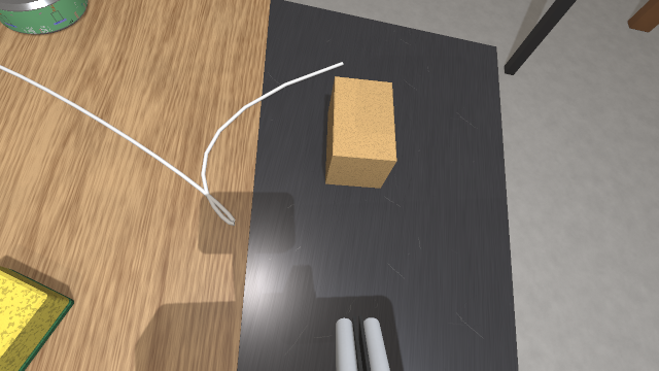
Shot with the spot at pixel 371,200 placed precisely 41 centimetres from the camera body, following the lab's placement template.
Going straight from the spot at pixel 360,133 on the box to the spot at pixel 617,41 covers 301.3 centimetres.
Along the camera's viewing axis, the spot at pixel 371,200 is 41 centimetres out.
